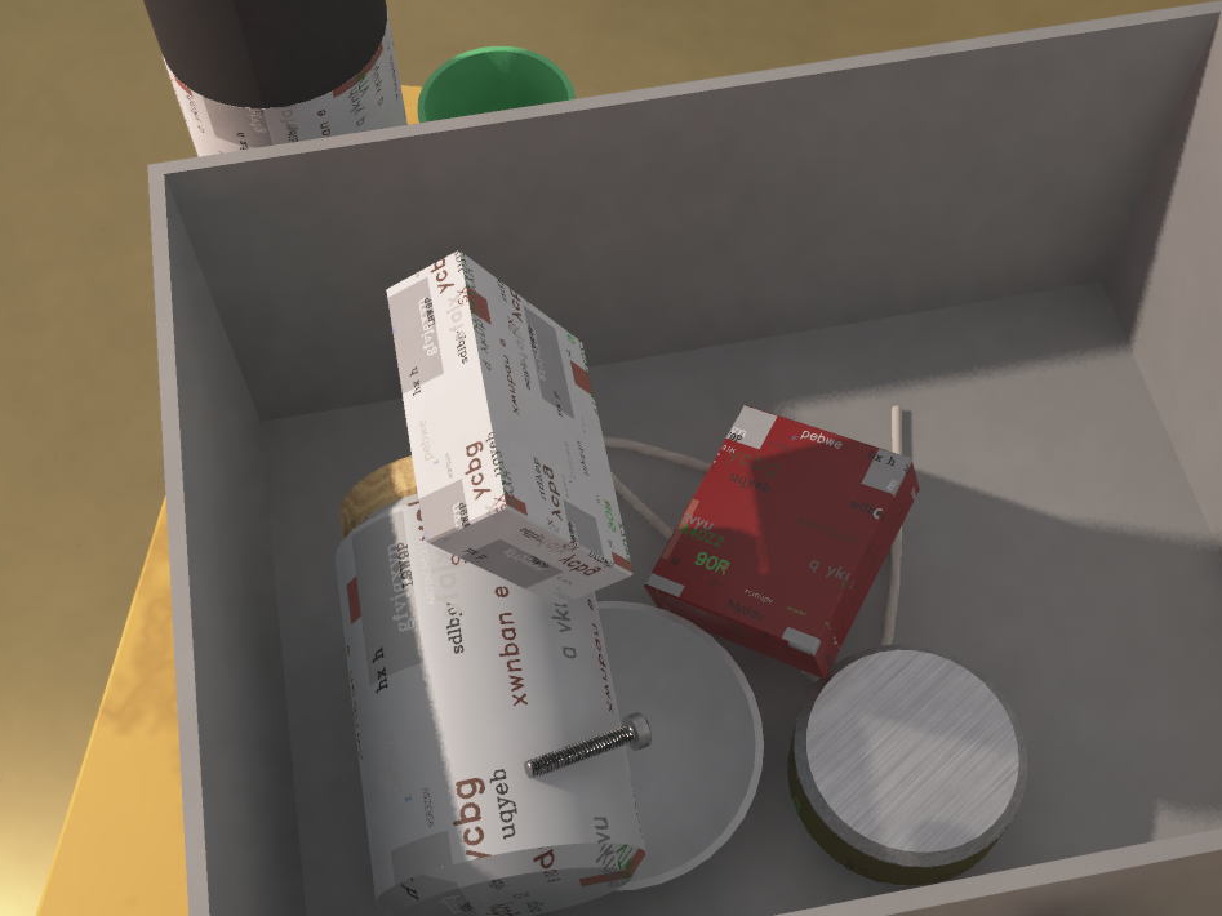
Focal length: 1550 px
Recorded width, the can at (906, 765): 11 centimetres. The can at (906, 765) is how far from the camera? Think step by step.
Real span ~ 11.0 cm (your figure)
Edge pixels: (795, 728), (1020, 803)
Span in the image = sqrt((1020 - 795)**2 + (803 - 728)**2) = 237 px
Depth = focal length * real span / span in the image = 1550 * 11.0 / 237 = 71.9 cm
